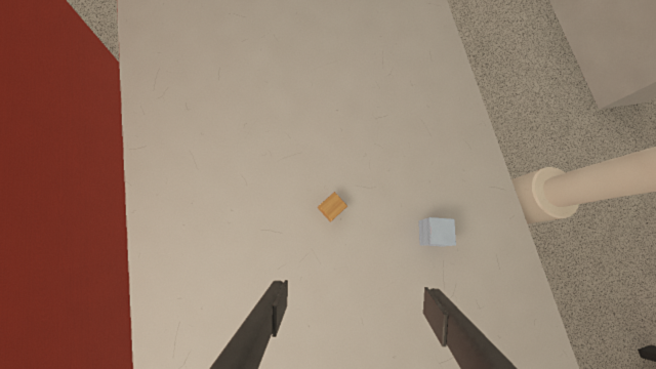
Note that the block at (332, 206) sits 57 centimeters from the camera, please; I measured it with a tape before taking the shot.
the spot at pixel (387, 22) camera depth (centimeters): 74
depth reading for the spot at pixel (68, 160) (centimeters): 84
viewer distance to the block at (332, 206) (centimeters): 57
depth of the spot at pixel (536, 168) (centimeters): 169
